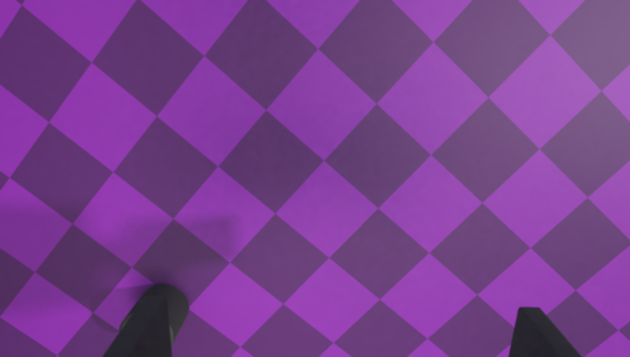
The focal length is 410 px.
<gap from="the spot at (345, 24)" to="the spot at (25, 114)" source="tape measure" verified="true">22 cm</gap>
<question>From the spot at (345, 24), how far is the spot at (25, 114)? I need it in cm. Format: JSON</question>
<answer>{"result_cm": 22}</answer>
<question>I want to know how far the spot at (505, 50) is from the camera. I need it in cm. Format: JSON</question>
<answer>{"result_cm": 26.3}</answer>
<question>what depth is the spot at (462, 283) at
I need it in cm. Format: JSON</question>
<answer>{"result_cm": 30.8}</answer>
